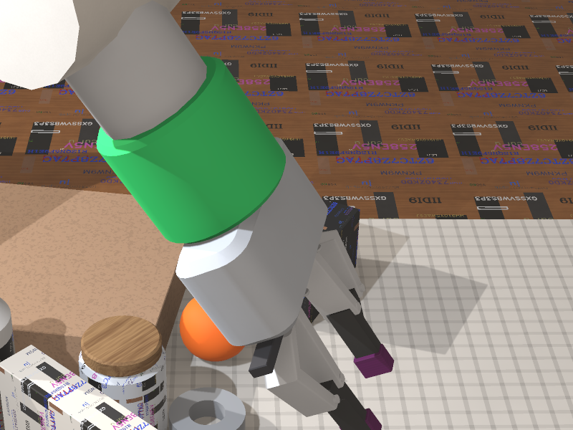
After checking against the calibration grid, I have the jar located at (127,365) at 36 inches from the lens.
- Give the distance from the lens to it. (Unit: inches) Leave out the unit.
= 36
